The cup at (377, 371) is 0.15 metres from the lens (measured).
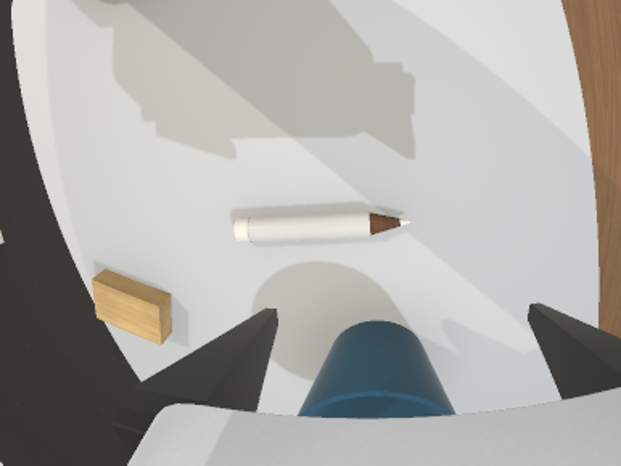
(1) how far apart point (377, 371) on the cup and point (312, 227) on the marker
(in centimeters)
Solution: It comes to 7.1 cm.
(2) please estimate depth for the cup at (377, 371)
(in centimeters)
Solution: The answer is 15 cm.
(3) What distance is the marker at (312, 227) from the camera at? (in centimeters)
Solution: 17.6 cm from the camera.
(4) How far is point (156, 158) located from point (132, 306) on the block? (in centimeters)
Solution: 8.9 cm
